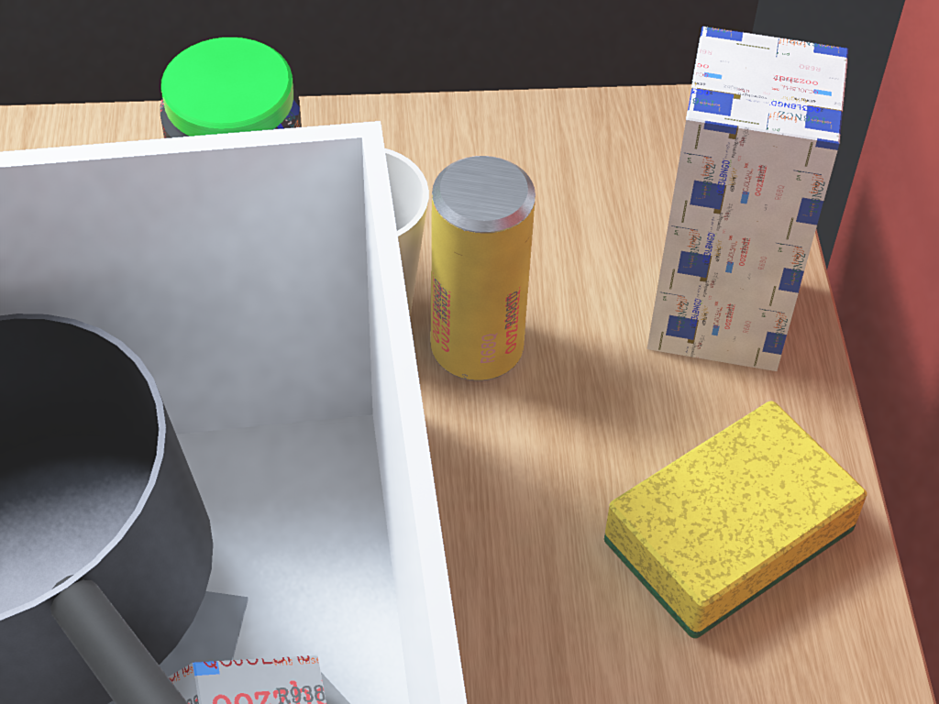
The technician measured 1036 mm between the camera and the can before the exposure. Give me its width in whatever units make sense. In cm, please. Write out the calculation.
Distance ≈ 103.6 cm (as stated)
Edges: (431, 267), (529, 269)
Apparent size = sqrt((529 - 431)^2 + (269 - 267)^2) = 98 px
Focal length ≈ 1720 px
Physical size = distance * apparent size / focal length = 103.6 * 98 / 1720 = 5.9 cm
